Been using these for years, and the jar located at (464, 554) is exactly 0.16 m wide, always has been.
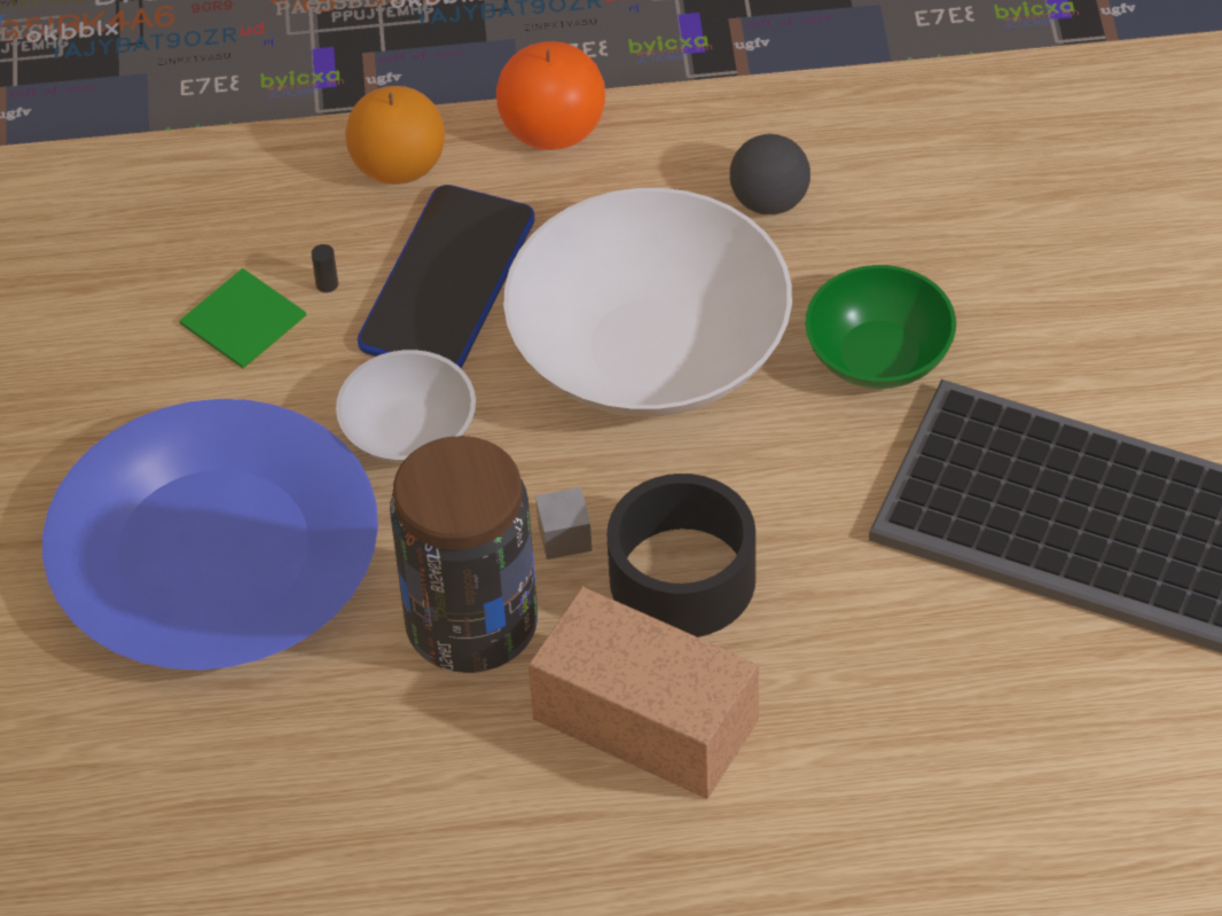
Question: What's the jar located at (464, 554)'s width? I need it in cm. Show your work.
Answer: Real size: about 16.0 cm (from the question)
So the width is 16.0 cm.
